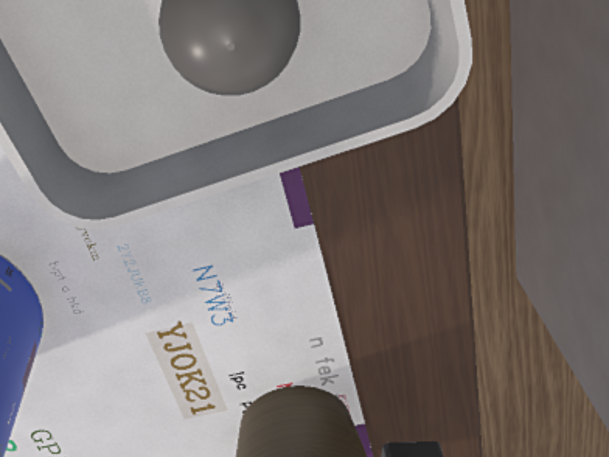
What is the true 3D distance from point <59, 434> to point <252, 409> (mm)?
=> 89 mm
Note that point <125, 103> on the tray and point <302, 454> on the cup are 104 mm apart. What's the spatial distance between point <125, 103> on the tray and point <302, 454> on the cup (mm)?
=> 104 mm
